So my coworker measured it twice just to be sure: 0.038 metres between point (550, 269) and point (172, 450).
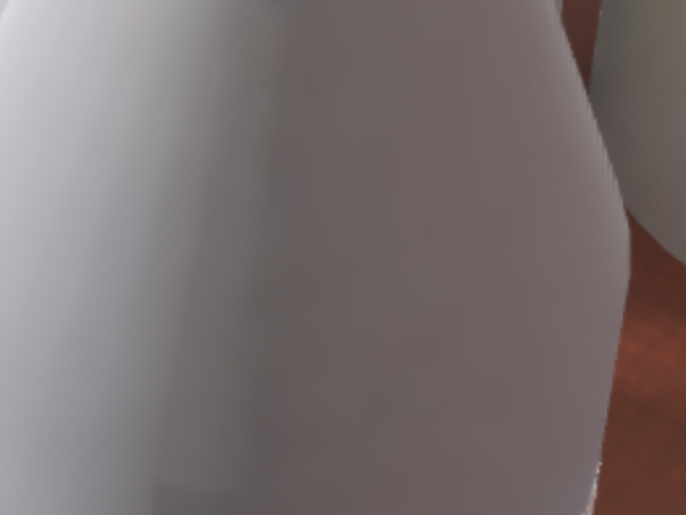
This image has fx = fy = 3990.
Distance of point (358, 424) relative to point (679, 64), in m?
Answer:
0.234
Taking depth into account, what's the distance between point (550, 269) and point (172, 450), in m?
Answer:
0.038
